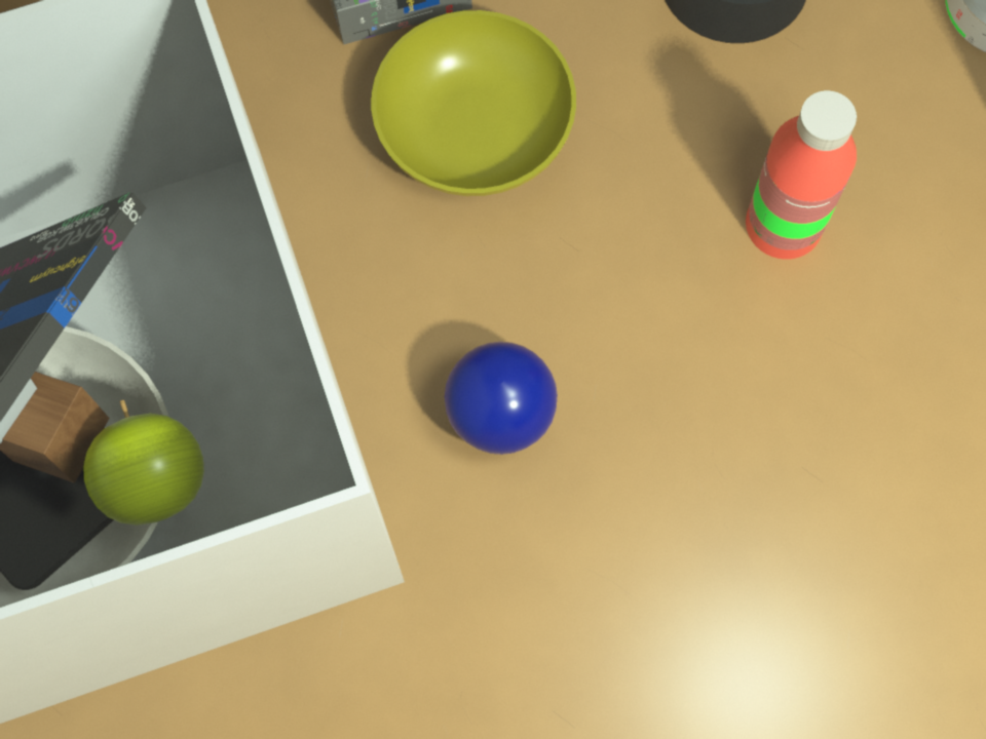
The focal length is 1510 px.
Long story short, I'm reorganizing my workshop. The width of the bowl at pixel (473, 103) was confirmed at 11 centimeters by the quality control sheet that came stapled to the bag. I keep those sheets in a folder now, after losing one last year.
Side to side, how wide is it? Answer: 11 centimeters
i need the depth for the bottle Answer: About 73 centimeters
